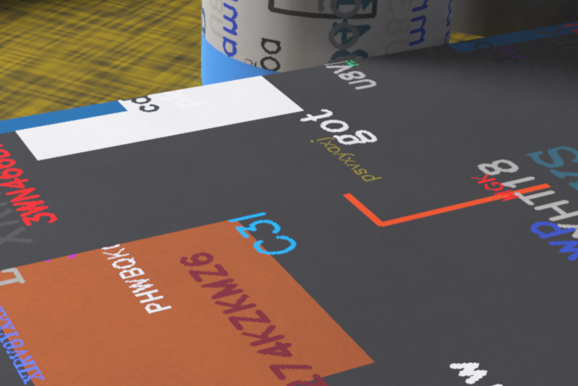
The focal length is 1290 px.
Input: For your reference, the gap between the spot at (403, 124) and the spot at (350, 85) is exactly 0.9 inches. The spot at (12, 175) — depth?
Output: 10.1 inches.
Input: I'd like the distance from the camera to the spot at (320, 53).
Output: That's 12.5 inches.
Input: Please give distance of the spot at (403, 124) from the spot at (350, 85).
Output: I'll go with the given 0.9 inches.
